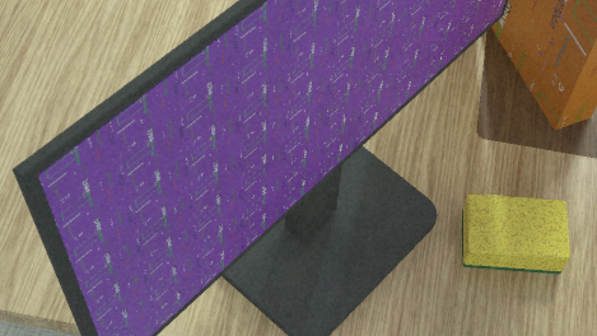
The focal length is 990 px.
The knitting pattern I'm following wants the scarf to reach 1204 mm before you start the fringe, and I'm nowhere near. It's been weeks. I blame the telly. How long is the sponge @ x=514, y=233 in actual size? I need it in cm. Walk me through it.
Distance ≈ 106.7 cm
Edge pixels: (462, 229), (567, 237)
Span in the image = √((567 − 462)² + (237 − 229)²) = 105 px
True span = distance × span in the image ÷ focal length = 106.7 × 105 ÷ 990 = 11.3 cm
